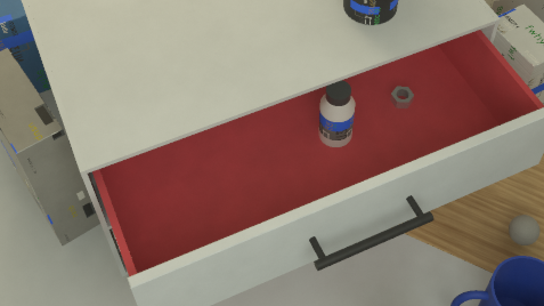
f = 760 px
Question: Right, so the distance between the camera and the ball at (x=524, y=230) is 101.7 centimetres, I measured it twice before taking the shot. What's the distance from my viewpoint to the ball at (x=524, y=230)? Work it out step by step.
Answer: Distance = 101.7 cm, as given
Answer: 101.7 cm
